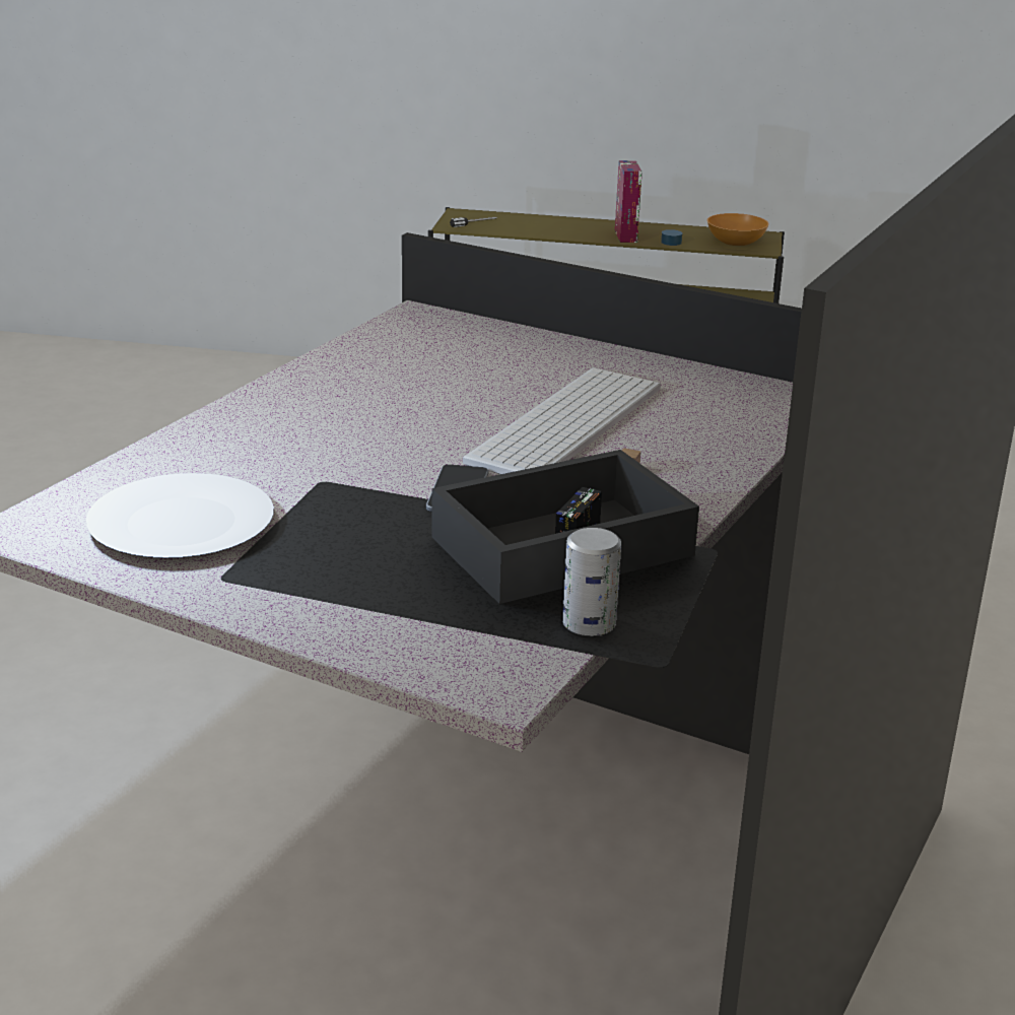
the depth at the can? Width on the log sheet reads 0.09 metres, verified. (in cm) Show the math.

Real span = 9.0 cm, as given
Edge pixels: (566, 581), (618, 583)
Span in pixels = sqrt((618 - 566)**2 + (583 - 581)**2) = 52 px
Focal length ~ 1540 px
Depth = focal length * real span / span in pixels = 1540 * 9.0 / 52 = 266.5 cm
